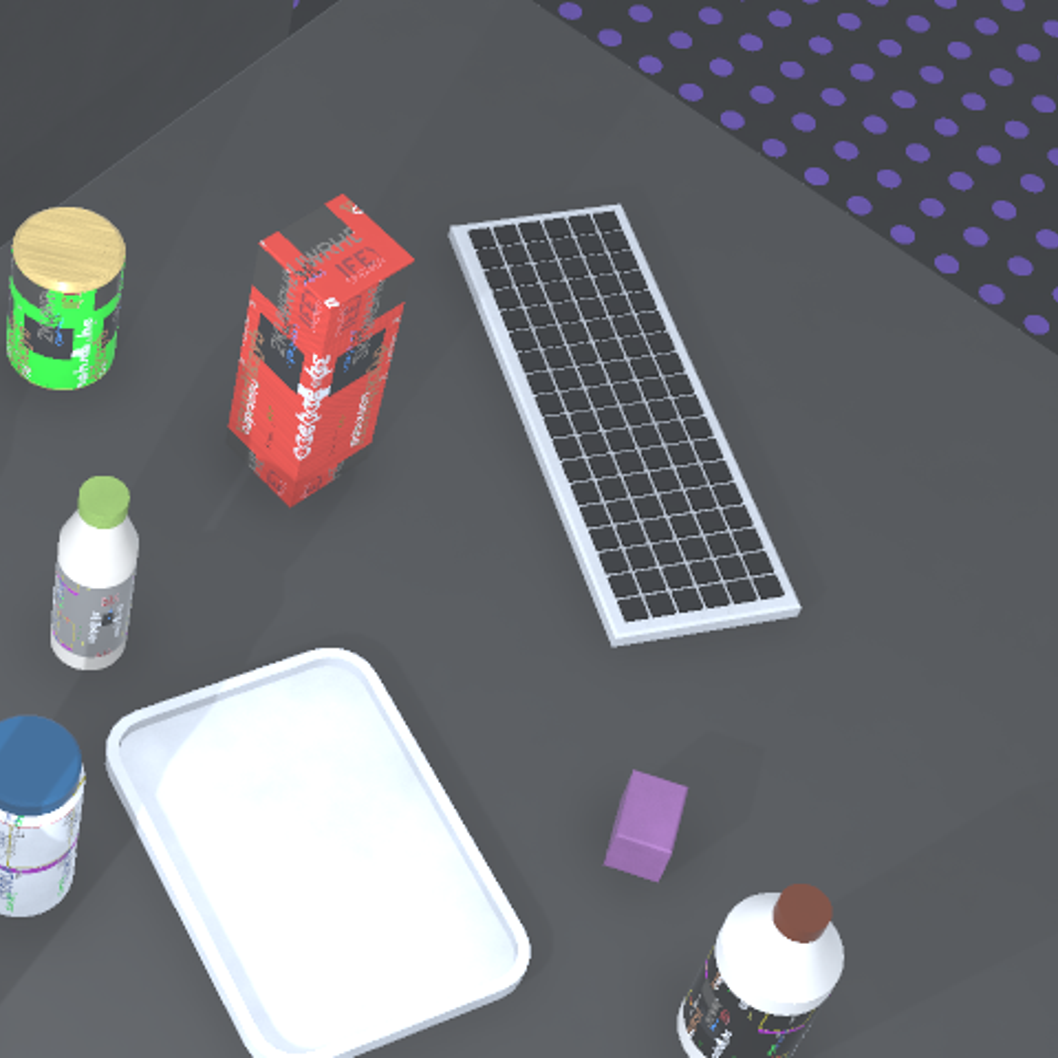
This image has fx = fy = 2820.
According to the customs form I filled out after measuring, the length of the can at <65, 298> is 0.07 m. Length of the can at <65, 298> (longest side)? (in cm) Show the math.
True span ≈ 7.0 cm (given)
So the length is 7.0 cm.
